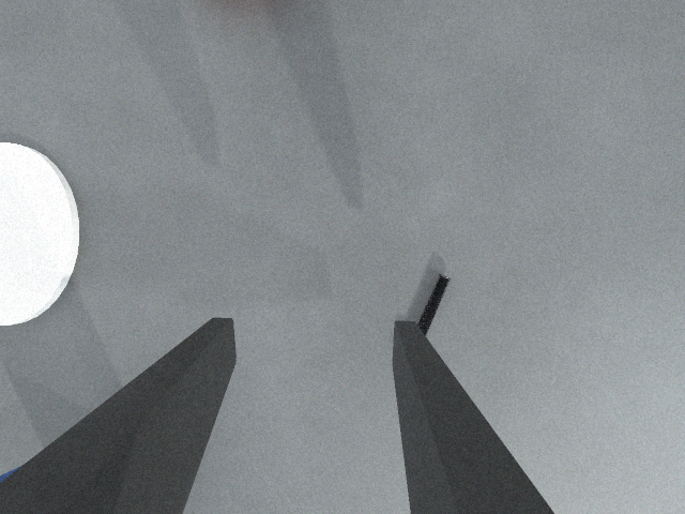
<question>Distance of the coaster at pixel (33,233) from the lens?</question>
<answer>0.205 metres</answer>
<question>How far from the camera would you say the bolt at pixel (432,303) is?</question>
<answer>0.157 metres</answer>
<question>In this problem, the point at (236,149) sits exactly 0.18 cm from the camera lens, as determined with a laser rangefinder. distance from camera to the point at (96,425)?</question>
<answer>0.069 metres</answer>
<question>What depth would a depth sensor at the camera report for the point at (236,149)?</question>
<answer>About 0.183 metres, going by the photo. Is 0.18 cm a typo?</answer>
